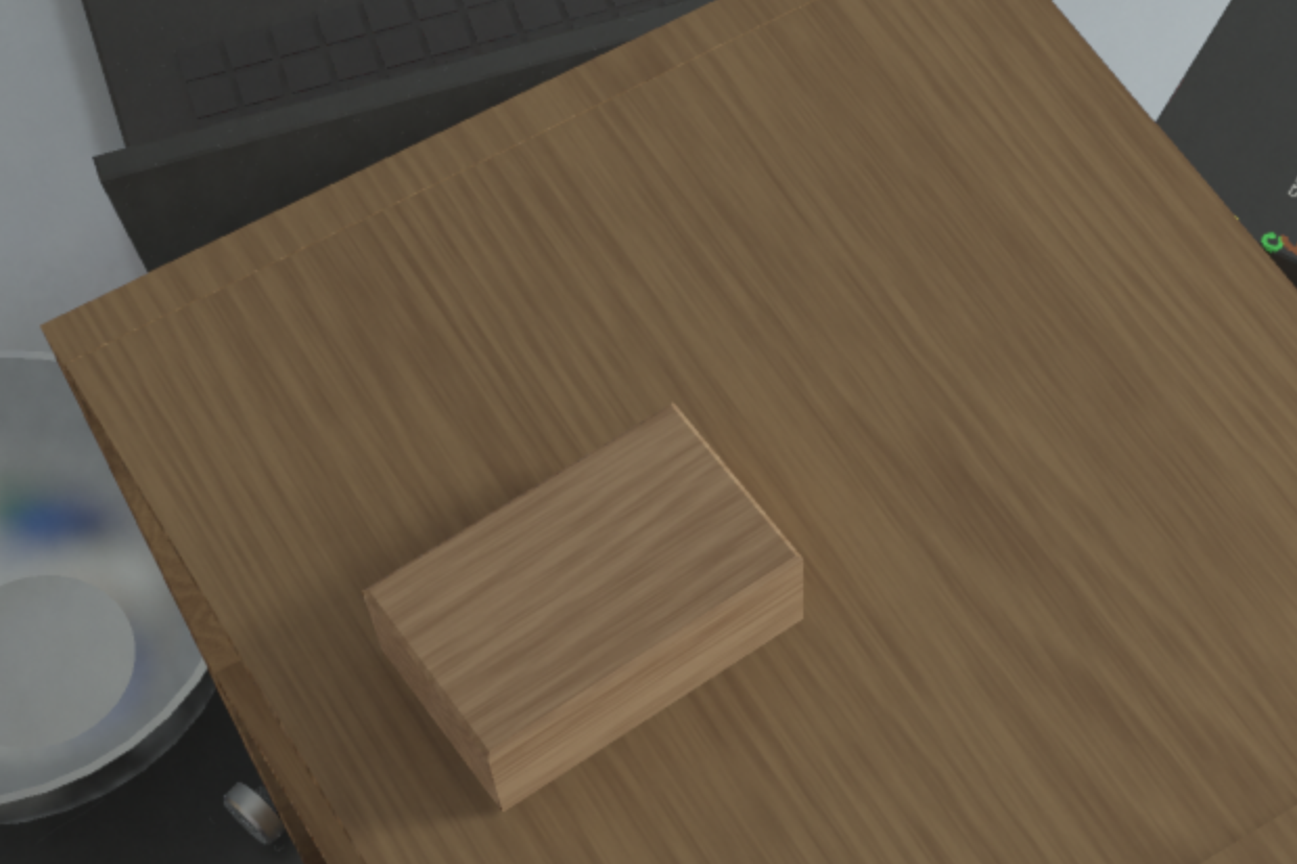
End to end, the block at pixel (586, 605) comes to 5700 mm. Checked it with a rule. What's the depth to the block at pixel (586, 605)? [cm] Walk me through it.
5700 mm can't be right, so I'll go by the picture.
Physical size ≈ 7.9 cm
Edge pixels: (426, 705), (749, 497)
Apparent size = √((749 - 426)² + (705 - 497)²) = 384 px
Focal length ≈ 2460 px
Depth = focal length × physical size / apparent size = 2460 × 7.9 / 384 = 50.6 cm
